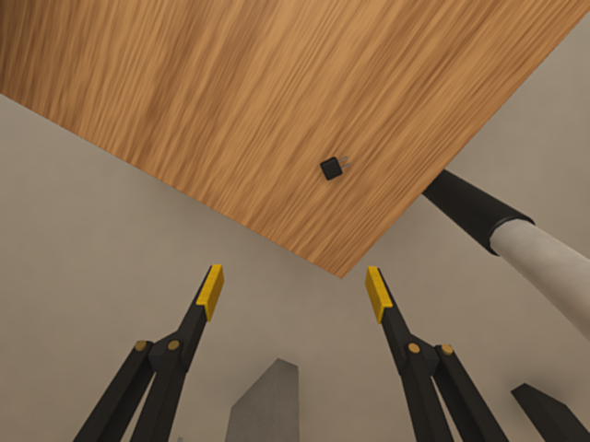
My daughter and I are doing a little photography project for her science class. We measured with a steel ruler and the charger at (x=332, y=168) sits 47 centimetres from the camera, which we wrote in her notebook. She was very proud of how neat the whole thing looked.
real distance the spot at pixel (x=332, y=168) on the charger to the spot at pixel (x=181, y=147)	26.4 centimetres
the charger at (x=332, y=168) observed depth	47 centimetres
